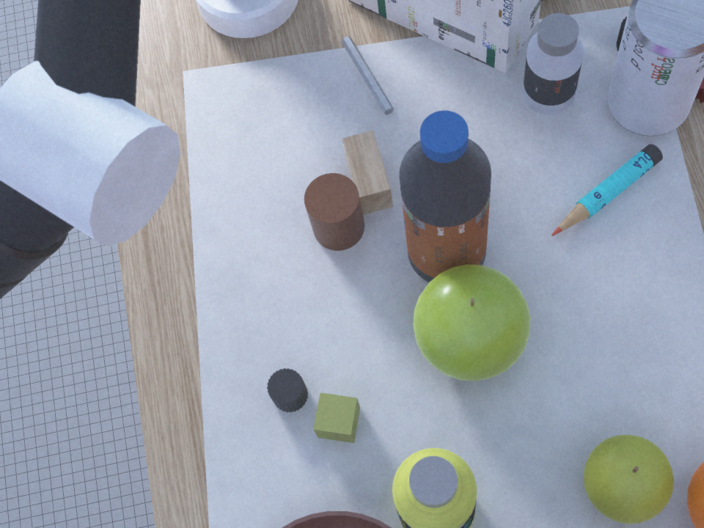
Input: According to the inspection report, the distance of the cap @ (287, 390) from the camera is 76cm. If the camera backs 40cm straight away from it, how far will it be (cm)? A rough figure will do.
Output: 116cm.
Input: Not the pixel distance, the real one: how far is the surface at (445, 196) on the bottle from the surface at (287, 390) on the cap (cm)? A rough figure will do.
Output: Around 19cm.
